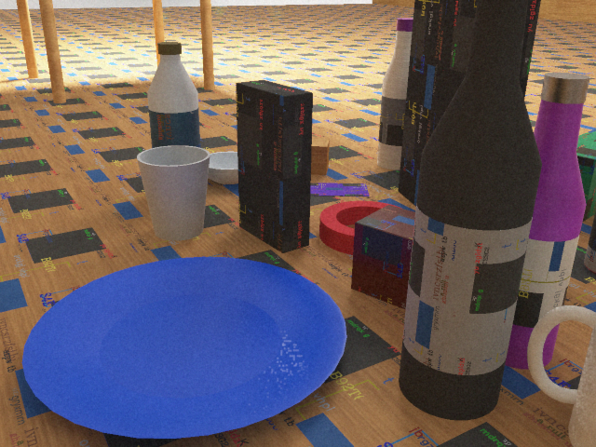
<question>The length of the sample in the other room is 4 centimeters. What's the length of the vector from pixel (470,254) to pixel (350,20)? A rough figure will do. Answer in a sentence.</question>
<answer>In the real scene, pixel (470,254) and pixel (350,20) are separated by 367 centimeters, point to point.</answer>
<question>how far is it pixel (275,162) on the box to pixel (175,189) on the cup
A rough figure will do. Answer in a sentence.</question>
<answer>The 3D distance between pixel (275,162) on the box and pixel (175,189) on the cup comes to 12 centimeters.</answer>
